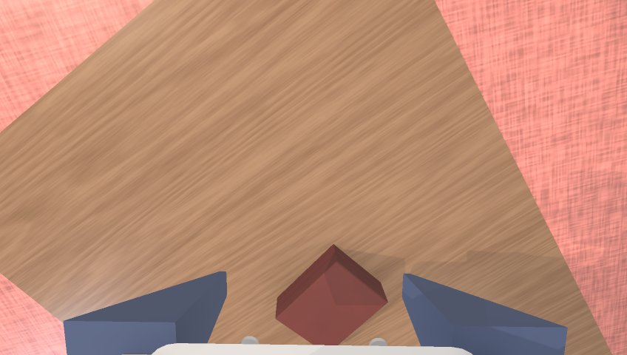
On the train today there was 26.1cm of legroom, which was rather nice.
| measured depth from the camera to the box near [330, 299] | 22.2cm |
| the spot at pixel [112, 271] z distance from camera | 23.5cm |
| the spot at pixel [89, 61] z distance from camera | 18.9cm |
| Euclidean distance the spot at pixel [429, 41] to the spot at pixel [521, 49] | 6cm |
